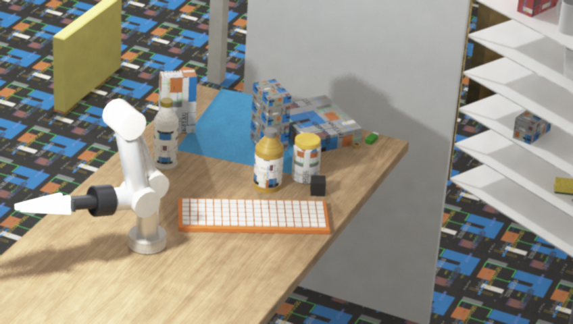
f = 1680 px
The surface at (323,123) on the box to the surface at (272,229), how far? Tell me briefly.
roughly 0.48 m

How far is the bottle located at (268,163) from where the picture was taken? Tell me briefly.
Somewhere near 4.07 m.

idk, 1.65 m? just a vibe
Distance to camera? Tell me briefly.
Around 4.07 m.

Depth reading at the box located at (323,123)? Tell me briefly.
Roughly 4.34 m.

